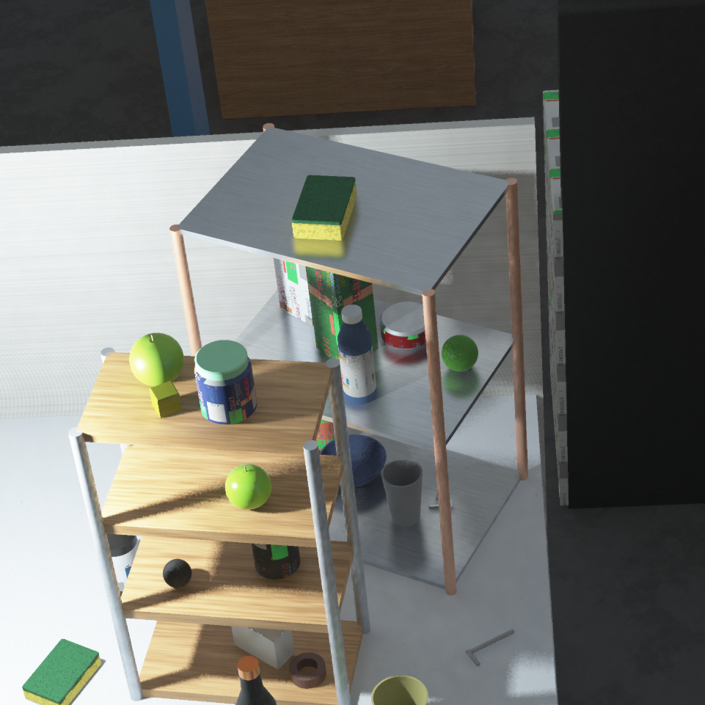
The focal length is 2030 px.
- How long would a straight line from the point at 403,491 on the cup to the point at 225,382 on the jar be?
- about 2.1 ft
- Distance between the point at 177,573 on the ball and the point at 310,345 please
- about 1.5 ft
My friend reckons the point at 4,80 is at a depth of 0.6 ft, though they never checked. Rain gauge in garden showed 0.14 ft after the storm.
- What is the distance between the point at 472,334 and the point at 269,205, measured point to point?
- about 1.4 ft
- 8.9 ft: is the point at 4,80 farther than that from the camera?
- yes
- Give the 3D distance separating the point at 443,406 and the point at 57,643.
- about 2.3 ft
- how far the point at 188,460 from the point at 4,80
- about 9.9 ft
